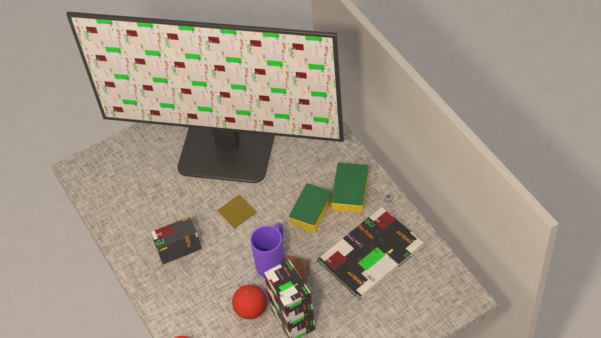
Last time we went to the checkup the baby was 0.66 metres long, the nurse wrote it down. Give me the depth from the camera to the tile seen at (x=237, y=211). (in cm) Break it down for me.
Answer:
Real size ≈ 6.7 cm
Opposite edges: (225, 219), (248, 203)
Size in pixels = √((248 − 225)² + (219 − 203)²) = 28 px
Focal length ≈ 1070 px
Depth = focal length × real size / size in pixels = 1070 × 6.7 / 28 = 256.0 cm
